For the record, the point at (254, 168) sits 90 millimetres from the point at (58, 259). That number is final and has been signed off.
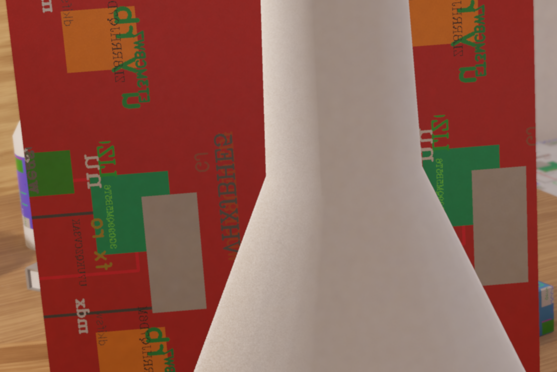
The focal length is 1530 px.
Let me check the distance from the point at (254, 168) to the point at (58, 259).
It comes to 90 millimetres.
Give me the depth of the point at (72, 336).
That's 643 millimetres.
